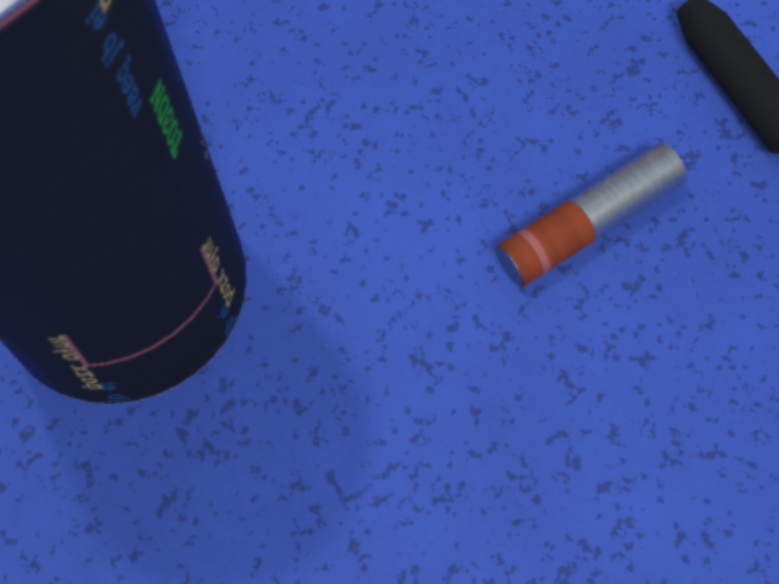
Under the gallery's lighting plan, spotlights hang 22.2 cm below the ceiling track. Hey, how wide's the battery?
about 1 cm
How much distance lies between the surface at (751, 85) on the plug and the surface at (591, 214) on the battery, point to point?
about 4.8 cm
